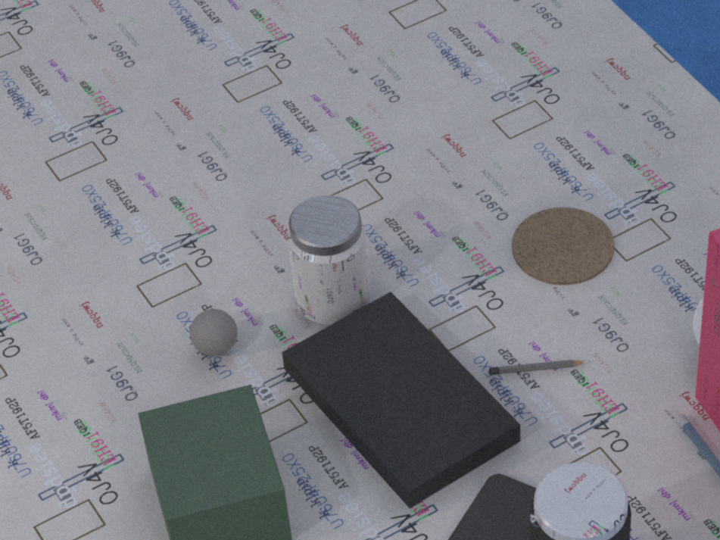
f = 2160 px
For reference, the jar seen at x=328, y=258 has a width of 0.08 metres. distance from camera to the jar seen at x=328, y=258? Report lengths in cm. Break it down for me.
True size = 8.0 cm (from the question)
Edge pixels: (290, 264), (366, 254)
Apparent size = sqrt((366 - 290)**2 + (264 - 254)**2) = 77 px
Distance = focal length * true size / apparent size = 2160 * 8.0 / 77 = 224.4 cm
